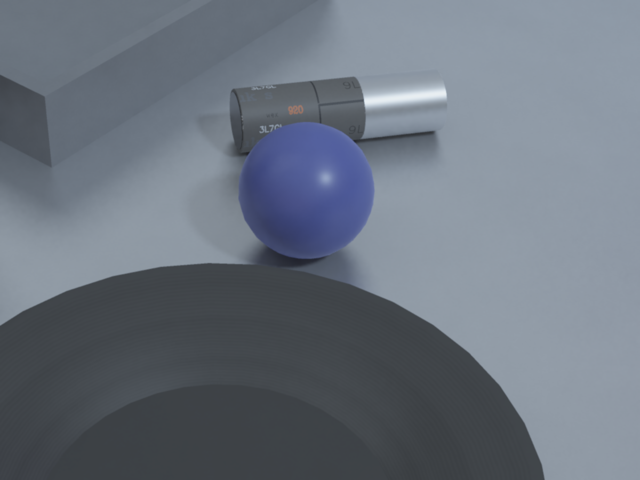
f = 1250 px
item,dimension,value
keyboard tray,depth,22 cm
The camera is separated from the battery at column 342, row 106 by 41 cm.
